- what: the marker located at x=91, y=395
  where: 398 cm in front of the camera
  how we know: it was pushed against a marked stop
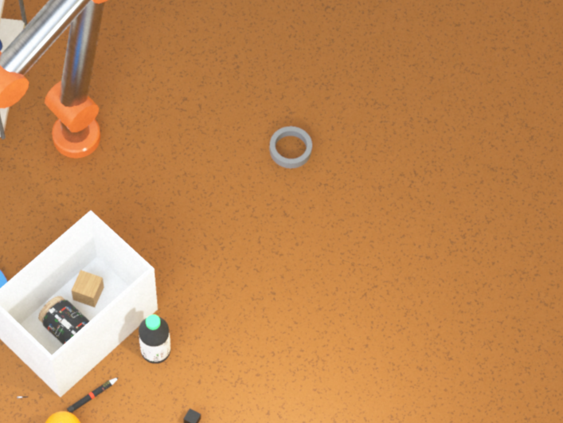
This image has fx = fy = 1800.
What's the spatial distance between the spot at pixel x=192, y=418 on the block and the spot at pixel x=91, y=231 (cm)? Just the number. 48
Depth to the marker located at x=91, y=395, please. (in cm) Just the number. 398
